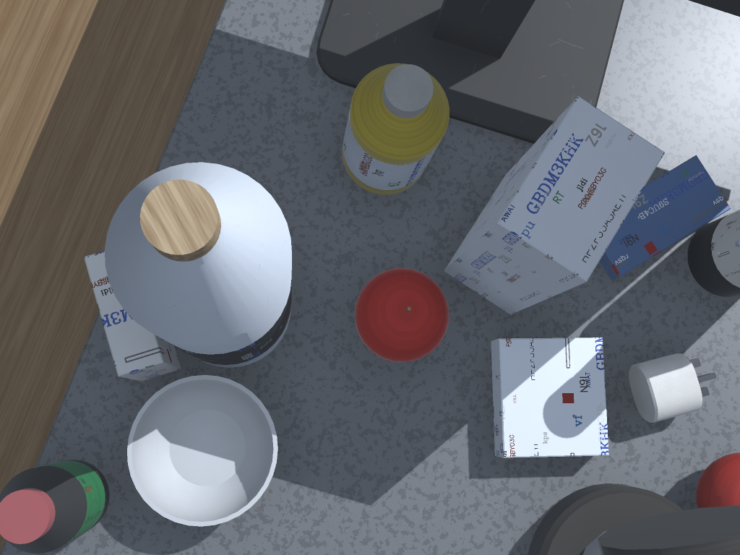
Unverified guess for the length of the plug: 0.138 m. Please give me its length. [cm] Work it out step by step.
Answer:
Distance from the camera ≈ 65.6 cm
Edge pixels: (633, 396), (715, 374)
Span in pixels = √((715 - 633)² + (396 - 374)²) = 85 px
Focal length ≈ 900 px
Real span = distance from the camera · span in pixels / focal length = 65.6 · 85 / 900 = 6.2 cm
